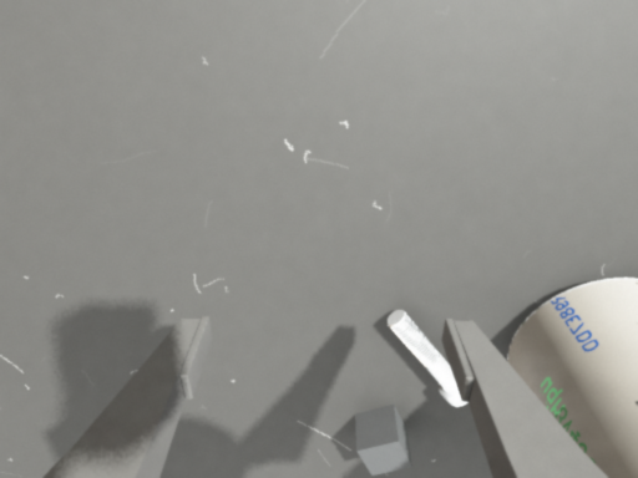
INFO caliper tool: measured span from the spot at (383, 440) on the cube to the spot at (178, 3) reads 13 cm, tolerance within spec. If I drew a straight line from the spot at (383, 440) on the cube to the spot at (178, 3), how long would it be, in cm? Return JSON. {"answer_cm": 13}
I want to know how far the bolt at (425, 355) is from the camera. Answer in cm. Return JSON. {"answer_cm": 12.4}
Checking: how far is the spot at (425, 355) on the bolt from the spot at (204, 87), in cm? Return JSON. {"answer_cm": 9.1}
